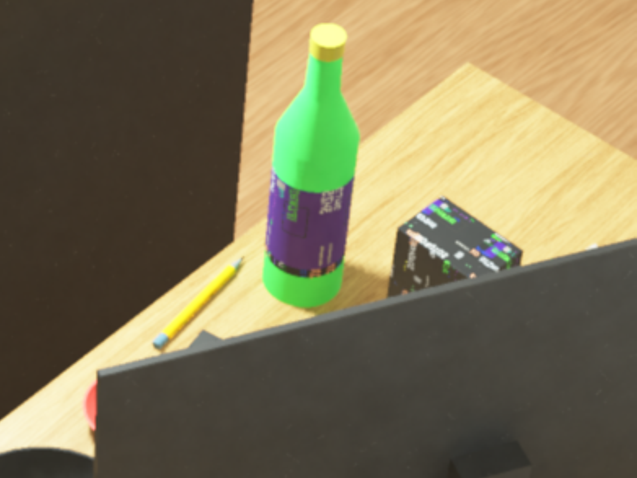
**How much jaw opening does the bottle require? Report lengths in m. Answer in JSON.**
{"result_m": 0.08}

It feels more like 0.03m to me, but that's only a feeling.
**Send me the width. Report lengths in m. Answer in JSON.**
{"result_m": 0.08}

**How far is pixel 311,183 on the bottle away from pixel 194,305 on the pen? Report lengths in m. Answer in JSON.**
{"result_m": 0.18}

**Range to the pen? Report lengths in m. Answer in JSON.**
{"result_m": 2.31}

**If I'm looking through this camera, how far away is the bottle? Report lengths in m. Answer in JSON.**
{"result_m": 2.21}

